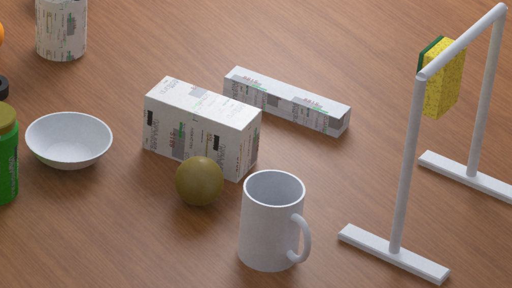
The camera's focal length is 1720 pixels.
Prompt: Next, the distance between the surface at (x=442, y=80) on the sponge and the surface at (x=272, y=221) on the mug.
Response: 0.29m

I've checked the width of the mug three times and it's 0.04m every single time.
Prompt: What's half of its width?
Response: 0.02m

